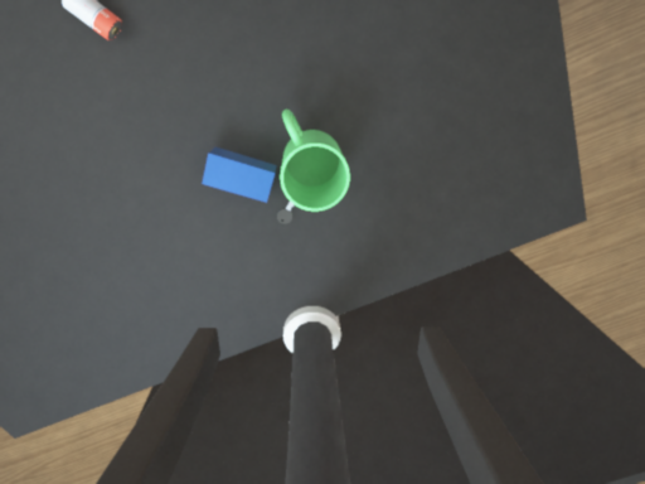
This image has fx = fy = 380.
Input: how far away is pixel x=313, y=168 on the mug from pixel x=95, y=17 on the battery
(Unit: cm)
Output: 28.6
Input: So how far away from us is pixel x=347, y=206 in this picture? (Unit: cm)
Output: 53.6
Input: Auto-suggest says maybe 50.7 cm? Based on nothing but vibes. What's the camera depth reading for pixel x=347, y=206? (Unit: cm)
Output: 53.6
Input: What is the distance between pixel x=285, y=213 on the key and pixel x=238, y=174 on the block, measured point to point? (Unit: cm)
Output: 9.2
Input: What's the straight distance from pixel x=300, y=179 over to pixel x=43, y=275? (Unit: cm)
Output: 39.9
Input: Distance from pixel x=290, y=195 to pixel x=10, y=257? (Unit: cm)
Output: 42.4
